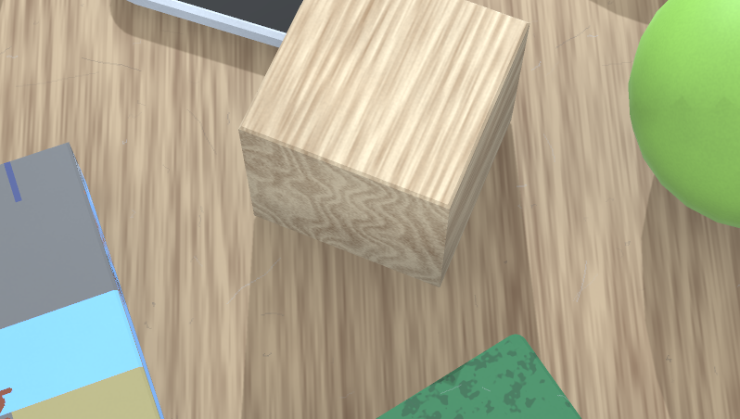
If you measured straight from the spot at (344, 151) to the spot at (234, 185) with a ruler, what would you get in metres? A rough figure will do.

Going straight from the spot at (344, 151) to the spot at (234, 185) covers 0.07 m.

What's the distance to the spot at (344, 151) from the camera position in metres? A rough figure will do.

The spot at (344, 151) is at a depth of 0.37 m.

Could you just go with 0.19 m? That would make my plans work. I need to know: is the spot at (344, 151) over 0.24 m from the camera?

Yes.

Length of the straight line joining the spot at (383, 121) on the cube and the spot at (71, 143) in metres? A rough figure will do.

The Euclidean distance from the spot at (383, 121) on the cube to the spot at (71, 143) measures 0.11 m.

